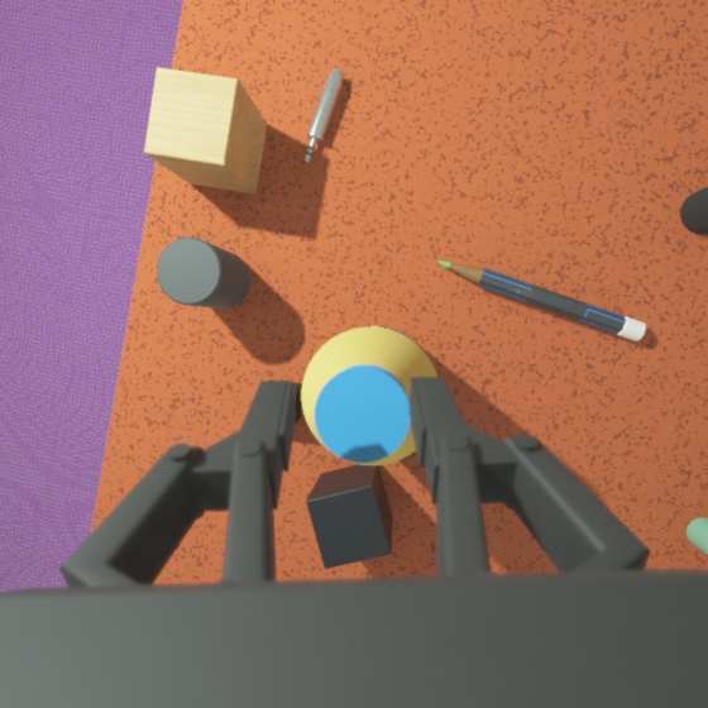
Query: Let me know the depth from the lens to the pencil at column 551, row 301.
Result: 27cm.
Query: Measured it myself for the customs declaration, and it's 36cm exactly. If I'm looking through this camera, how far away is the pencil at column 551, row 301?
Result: 36cm.
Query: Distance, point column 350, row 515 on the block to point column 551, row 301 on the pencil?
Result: 20.8cm.
